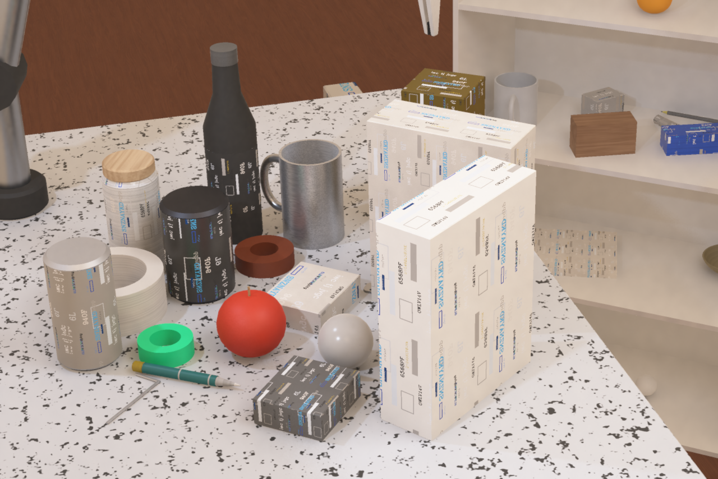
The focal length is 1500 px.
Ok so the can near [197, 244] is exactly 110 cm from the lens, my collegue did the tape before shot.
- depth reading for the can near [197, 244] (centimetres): 110
